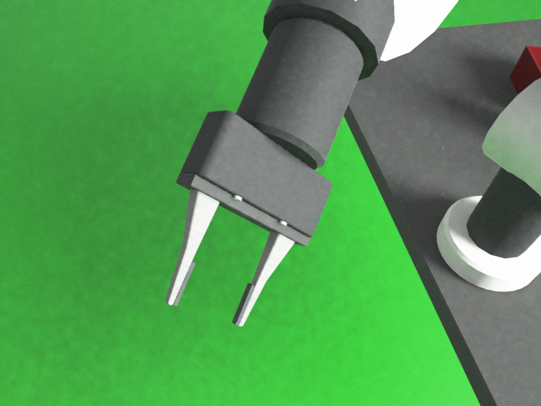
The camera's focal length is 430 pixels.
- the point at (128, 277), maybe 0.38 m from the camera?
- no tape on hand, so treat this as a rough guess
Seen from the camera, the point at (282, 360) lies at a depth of 1.38 m.
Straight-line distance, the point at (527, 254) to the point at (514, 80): 0.4 m.
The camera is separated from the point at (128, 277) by 1.55 m.
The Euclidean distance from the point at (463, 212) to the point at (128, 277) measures 1.29 m.
